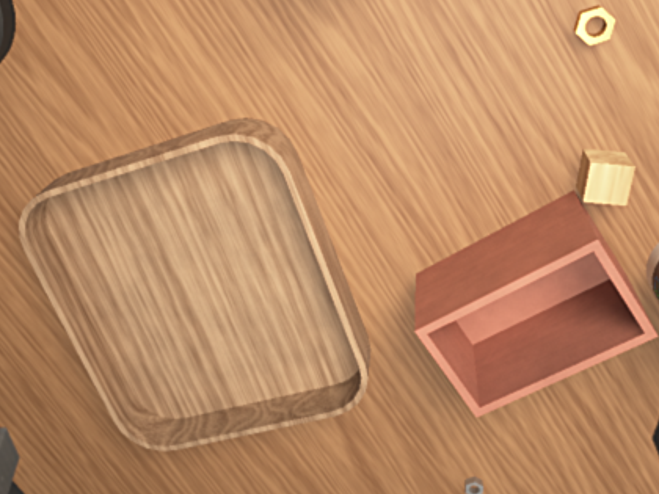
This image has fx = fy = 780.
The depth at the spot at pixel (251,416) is 0.593 m.
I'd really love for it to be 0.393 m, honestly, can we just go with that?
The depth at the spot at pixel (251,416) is 0.593 m.
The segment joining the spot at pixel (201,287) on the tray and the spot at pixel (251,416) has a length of 0.106 m.
